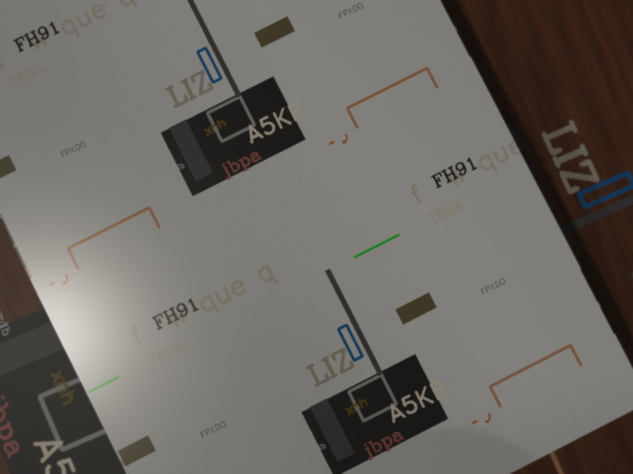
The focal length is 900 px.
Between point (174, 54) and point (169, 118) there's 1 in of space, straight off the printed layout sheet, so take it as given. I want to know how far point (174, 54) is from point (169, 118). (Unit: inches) 1 in
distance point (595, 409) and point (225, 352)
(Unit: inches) approx. 5.7 in
